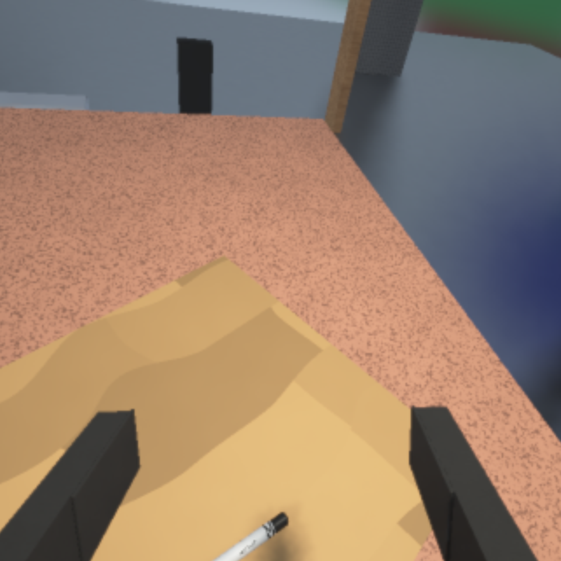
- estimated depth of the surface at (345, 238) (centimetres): 43.2
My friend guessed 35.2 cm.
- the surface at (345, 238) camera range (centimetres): 43.2
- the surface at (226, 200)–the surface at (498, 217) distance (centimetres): 166.4
